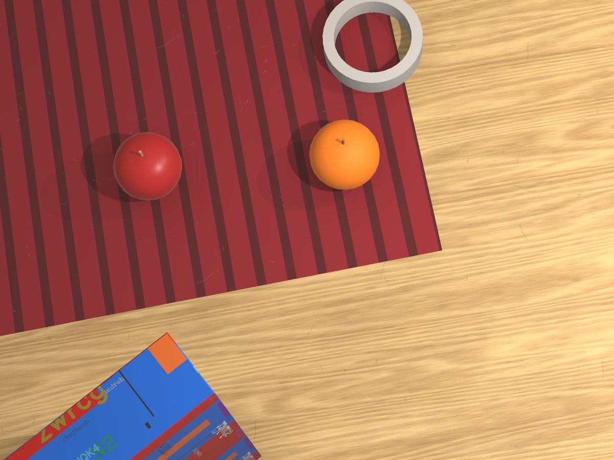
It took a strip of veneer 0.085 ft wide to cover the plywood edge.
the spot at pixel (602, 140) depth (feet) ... 4
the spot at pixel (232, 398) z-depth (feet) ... 4
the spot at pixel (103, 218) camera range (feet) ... 4
